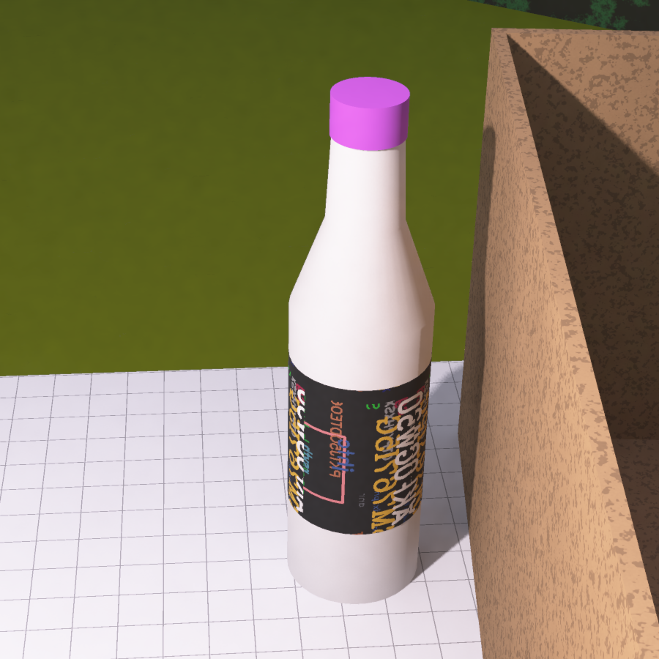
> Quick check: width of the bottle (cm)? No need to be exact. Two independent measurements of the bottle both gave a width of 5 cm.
5 cm
